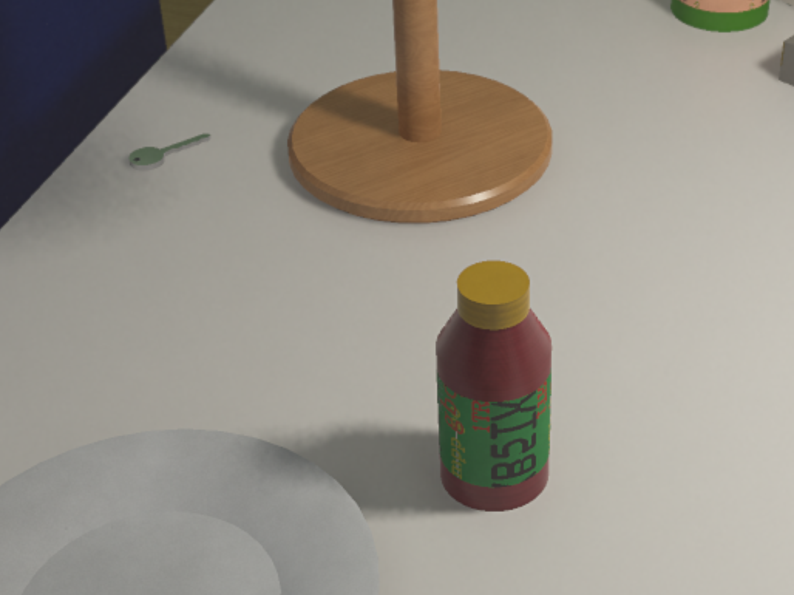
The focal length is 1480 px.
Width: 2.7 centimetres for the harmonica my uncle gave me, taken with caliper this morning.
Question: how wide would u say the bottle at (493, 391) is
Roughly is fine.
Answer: 5 centimetres

